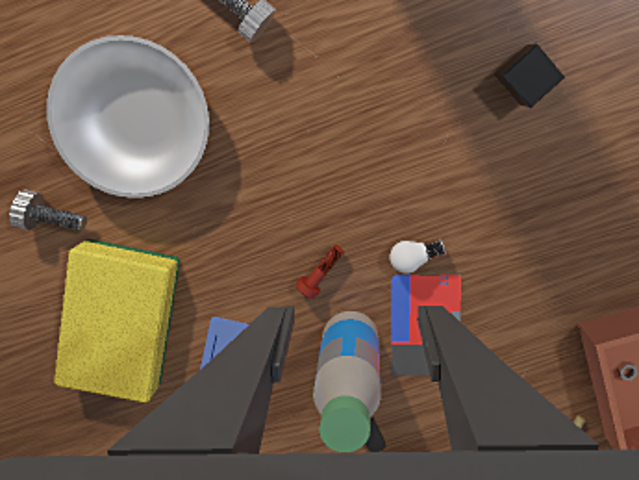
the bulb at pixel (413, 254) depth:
42.8 cm
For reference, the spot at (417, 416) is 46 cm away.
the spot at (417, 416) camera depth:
46 cm
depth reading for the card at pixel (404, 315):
43.6 cm
